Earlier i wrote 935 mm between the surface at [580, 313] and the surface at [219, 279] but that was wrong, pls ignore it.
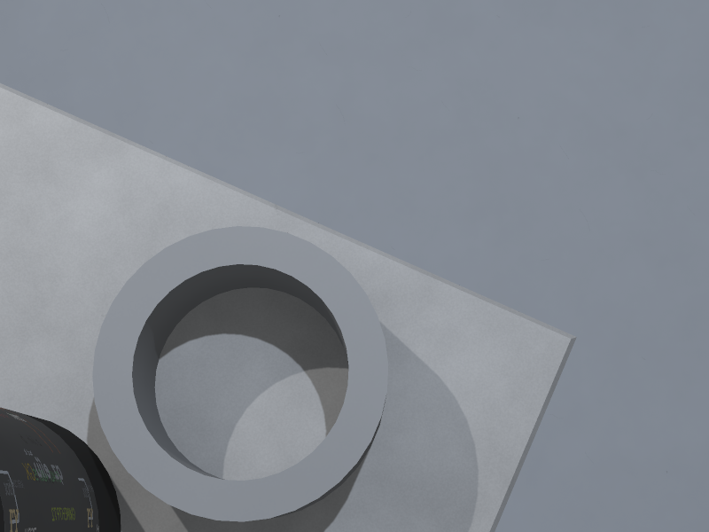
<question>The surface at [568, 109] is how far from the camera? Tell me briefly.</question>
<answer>Somewhere near 1156 mm.</answer>
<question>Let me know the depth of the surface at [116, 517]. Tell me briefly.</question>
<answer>About 465 mm.</answer>
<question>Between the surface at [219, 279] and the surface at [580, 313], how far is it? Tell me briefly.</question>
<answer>About 704 mm, straight-line.</answer>
